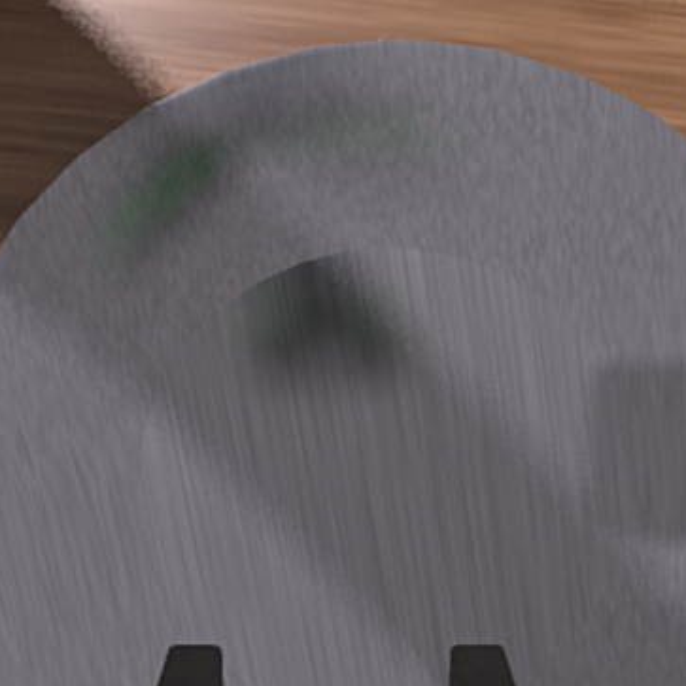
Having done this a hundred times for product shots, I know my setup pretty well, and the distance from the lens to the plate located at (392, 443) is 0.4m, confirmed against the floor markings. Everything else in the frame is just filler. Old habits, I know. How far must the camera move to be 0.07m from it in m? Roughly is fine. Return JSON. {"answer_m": 0.33}
